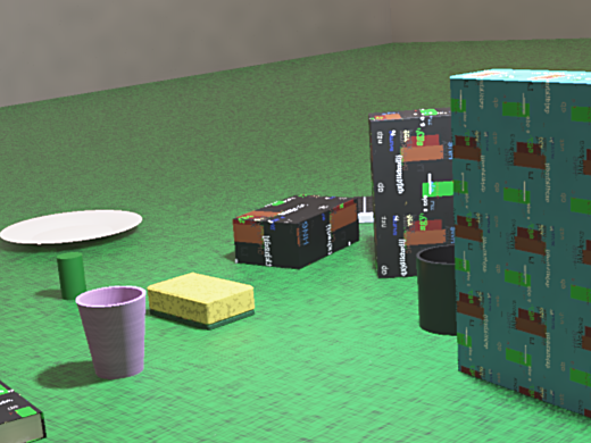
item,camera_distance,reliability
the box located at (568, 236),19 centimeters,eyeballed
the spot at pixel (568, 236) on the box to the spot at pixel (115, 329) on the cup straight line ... 43 centimeters
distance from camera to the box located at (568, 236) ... 87 centimeters
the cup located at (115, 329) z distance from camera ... 102 centimeters
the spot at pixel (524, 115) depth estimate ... 88 centimeters
